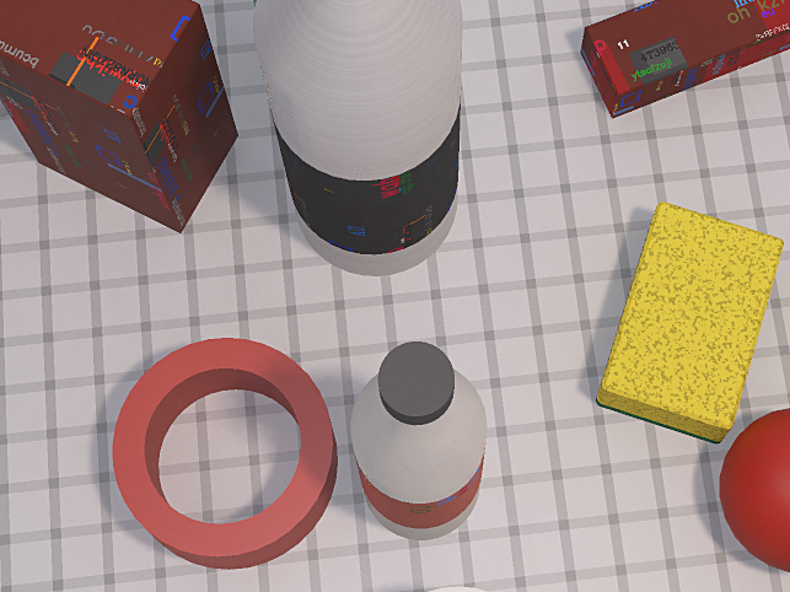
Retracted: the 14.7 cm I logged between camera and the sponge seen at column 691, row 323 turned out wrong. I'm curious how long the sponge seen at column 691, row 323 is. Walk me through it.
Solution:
Depth ≈ 93.1 cm
Opposite edges: (660, 425), (723, 221)
Size in pixels = sqrt((723 - 660)^2 + (425 - 221)^2) = 214 px
Focal length ≈ 1820 px
True size = depth * size in pixels / focal length = 93.1 * 214 / 1820 = 10.9 cm
